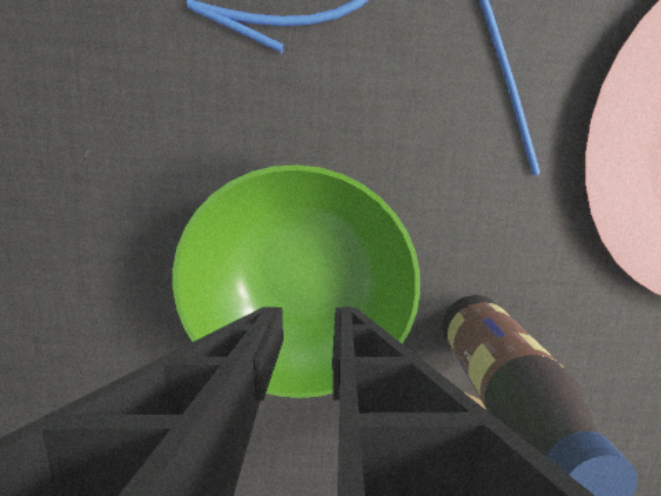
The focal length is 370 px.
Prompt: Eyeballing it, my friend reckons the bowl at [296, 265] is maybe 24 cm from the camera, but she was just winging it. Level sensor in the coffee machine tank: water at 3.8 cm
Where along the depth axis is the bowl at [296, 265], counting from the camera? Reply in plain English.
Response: 26.9 cm from the camera.

